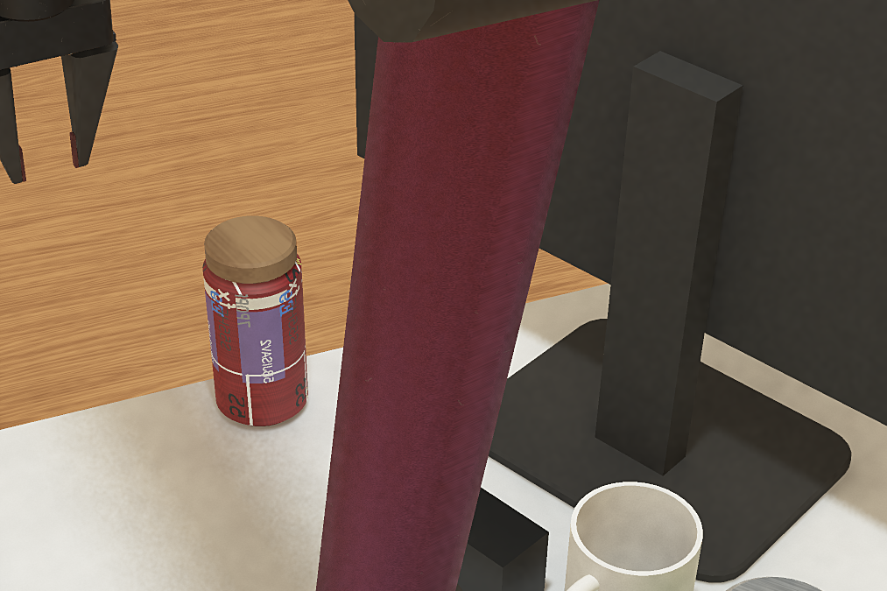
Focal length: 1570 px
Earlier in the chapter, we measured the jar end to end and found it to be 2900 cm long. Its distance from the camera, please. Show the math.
2900 cm can't be right, so I'll go by the picture.
Real span: about 13.8 cm
Opposite edges: (247, 216), (267, 425)
Span in the image = sqrt((267 - 247)^2 + (425 - 216)^2) = 210 px
Distance = focal length * real span / span in the image = 1570 * 13.8 / 210 = 103.2 cm
